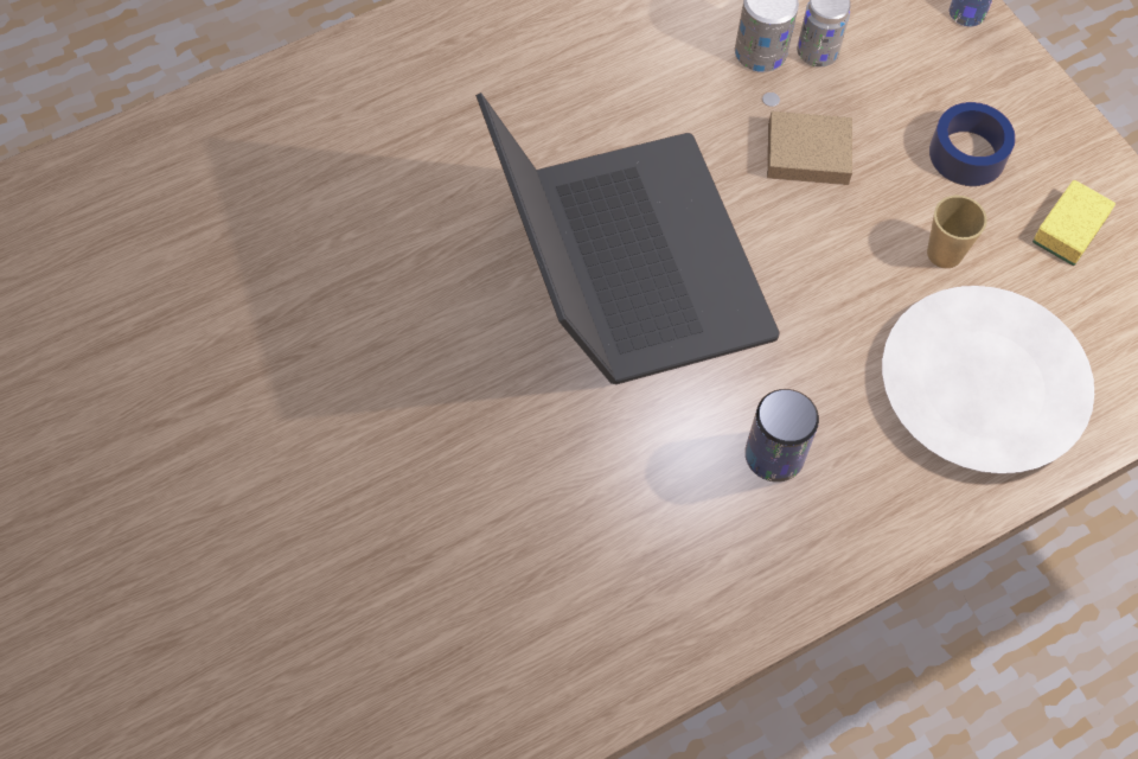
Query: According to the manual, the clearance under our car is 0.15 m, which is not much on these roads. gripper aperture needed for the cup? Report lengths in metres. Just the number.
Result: 0.09
